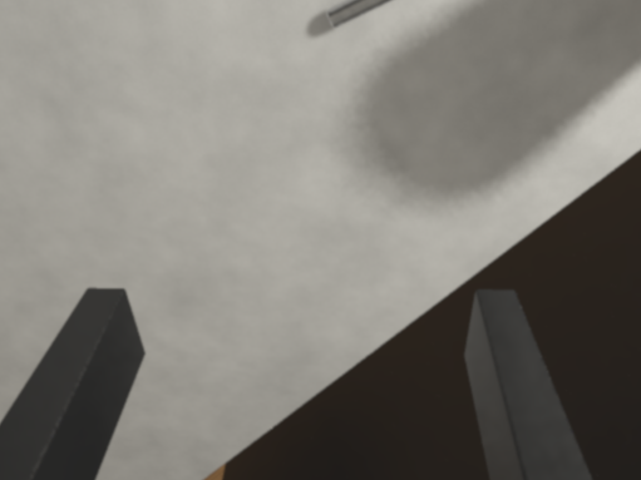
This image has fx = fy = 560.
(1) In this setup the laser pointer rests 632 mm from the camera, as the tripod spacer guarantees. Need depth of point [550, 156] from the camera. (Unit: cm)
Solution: 32.8 centimetres
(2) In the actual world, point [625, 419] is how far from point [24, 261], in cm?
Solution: 58.2 centimetres
